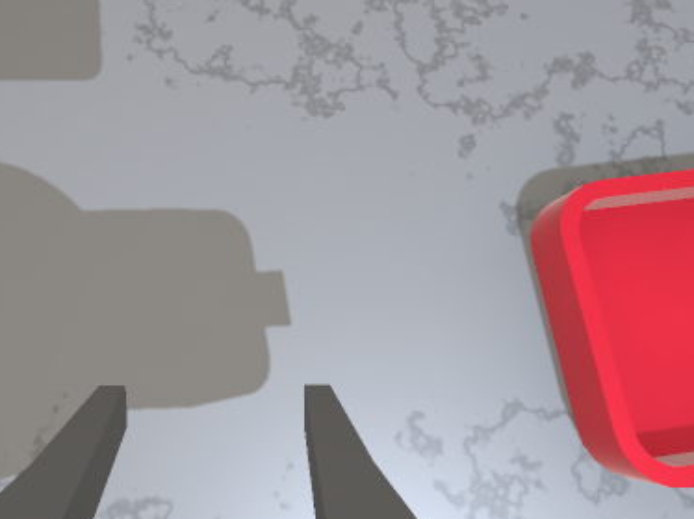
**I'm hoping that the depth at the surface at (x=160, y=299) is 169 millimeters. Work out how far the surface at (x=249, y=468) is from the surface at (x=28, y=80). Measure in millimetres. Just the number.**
153

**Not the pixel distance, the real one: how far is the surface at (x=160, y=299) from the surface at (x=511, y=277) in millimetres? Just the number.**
119

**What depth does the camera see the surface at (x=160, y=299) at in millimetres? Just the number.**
193

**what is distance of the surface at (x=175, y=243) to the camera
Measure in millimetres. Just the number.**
198

